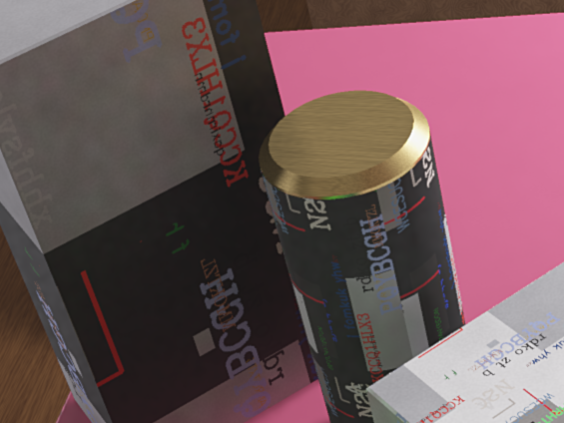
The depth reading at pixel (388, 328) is 45cm.
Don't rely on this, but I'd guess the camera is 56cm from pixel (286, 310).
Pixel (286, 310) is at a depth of 52cm.
